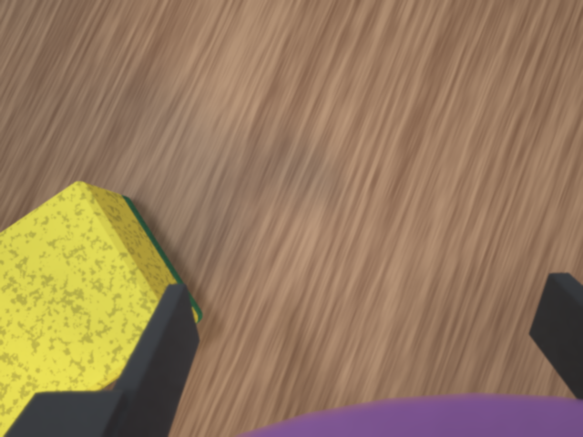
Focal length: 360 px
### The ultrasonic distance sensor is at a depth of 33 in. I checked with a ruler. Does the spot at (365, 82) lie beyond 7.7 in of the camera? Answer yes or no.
No.

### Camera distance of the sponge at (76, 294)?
4.8 in.

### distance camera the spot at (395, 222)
6.1 in.

